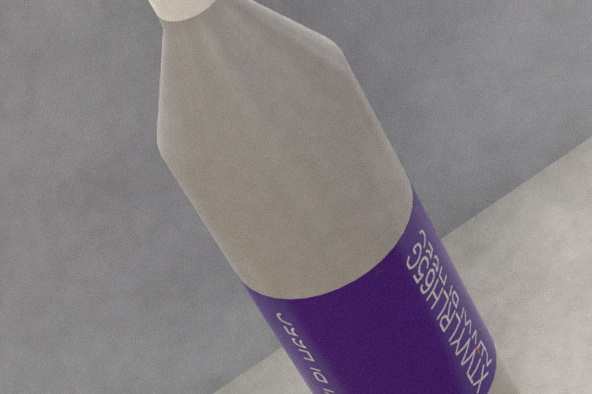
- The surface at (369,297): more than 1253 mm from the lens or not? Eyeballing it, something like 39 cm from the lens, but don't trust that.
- No
